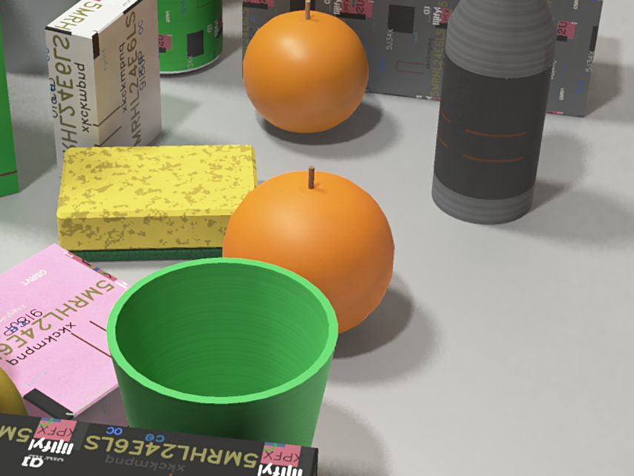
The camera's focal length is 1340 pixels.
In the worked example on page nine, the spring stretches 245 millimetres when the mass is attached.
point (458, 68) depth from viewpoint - 628 millimetres
